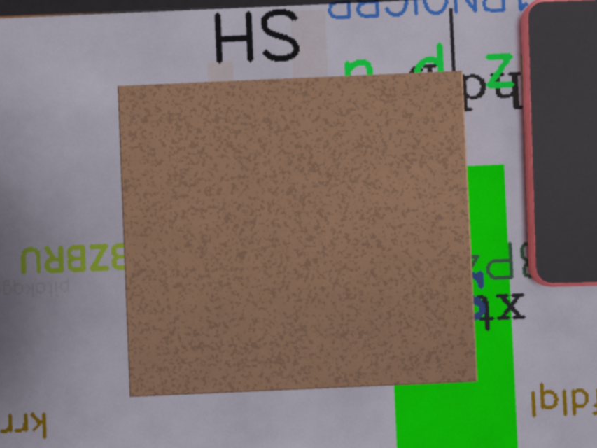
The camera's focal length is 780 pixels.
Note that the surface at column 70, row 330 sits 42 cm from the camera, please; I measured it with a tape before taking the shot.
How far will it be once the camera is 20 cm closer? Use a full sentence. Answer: It works out to 22 cm.
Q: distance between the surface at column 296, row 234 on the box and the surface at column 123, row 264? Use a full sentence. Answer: Measured point to point, the surface at column 296, row 234 on the box and the surface at column 123, row 264 are 10.7 cm apart.
